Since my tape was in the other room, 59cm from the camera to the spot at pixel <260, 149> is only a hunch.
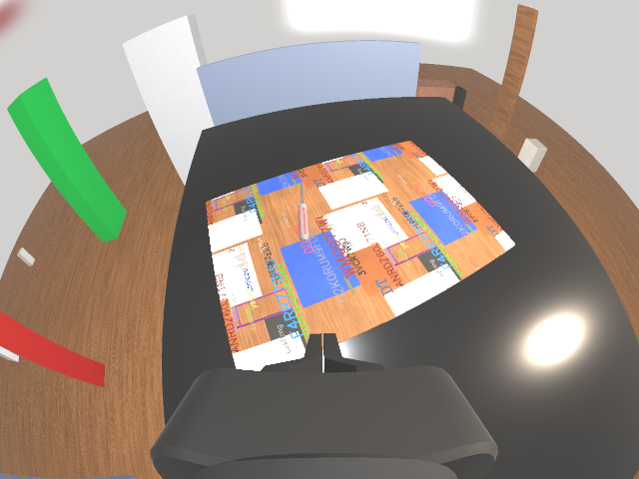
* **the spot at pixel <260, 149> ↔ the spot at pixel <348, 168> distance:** 17cm
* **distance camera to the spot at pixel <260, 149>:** 43cm
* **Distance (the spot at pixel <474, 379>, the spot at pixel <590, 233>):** 251cm
